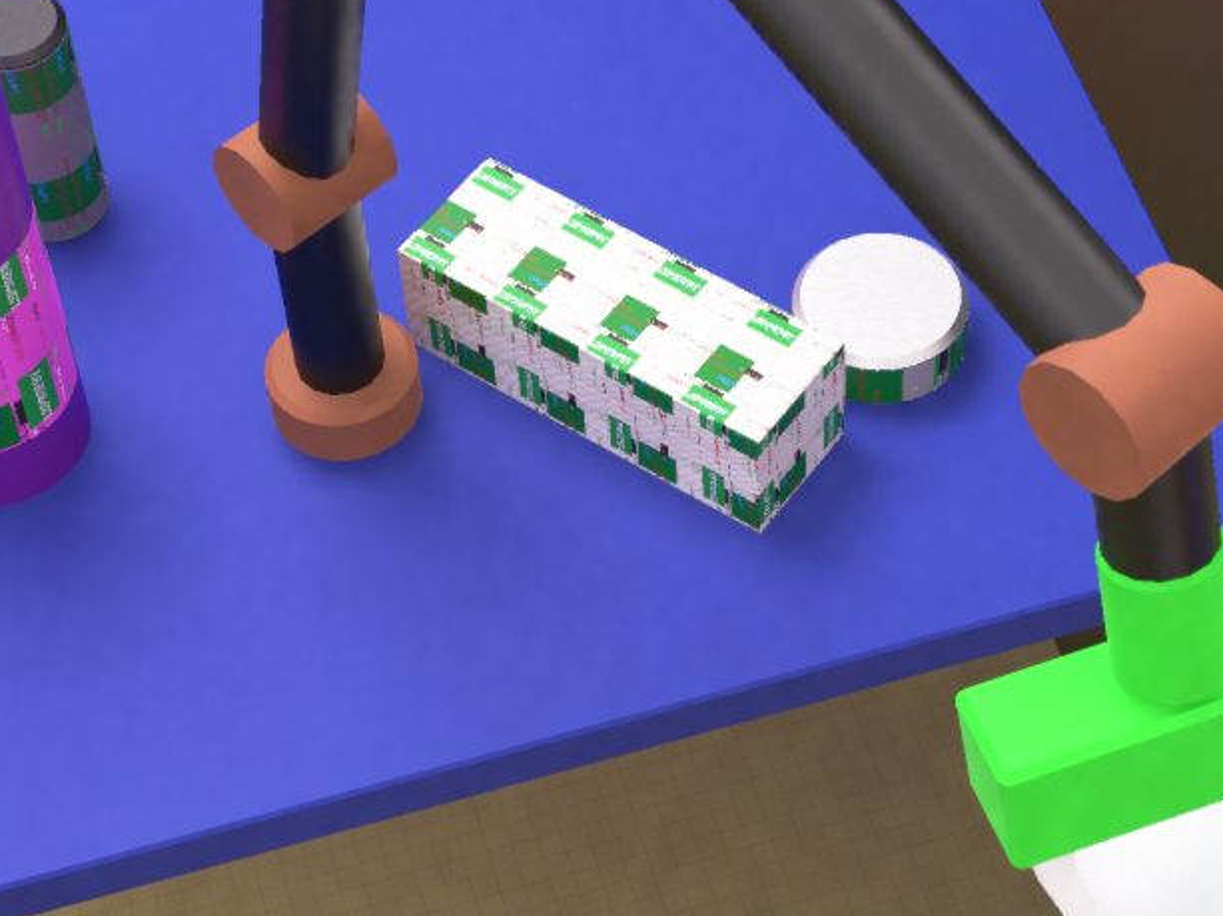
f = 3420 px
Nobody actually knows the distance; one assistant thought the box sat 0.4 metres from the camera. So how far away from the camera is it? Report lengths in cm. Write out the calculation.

Physical span ≈ 9.7 cm
Edge pixels: (572, 430), (669, 251)
Span in pixels = √((669 - 572)² + (430 - 251)²) = 204 px
Distance = focal length · physical span / span in pixels = 3420 · 9.7 / 204 = 162.6 cm
